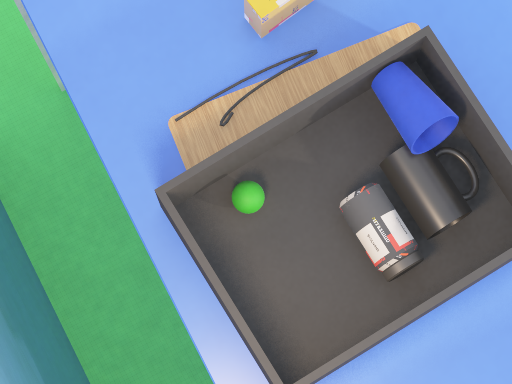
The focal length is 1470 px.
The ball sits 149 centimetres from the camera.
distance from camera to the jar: 147 centimetres
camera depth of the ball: 149 centimetres
